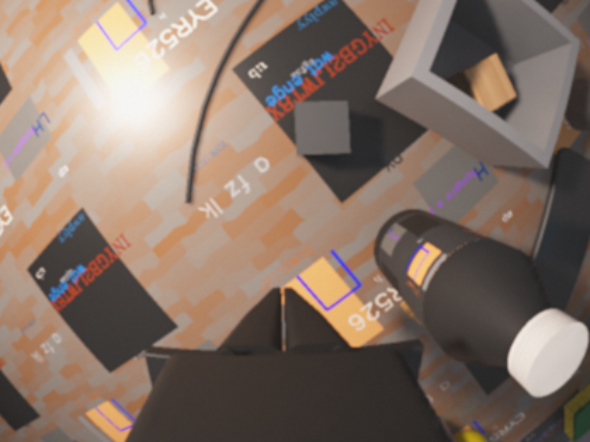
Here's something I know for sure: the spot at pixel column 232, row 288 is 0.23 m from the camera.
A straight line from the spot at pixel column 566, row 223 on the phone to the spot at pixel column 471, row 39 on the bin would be 0.169 m long.
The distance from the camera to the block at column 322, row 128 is 0.182 m.
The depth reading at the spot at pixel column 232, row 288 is 0.23 m.
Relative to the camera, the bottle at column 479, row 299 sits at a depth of 0.109 m.
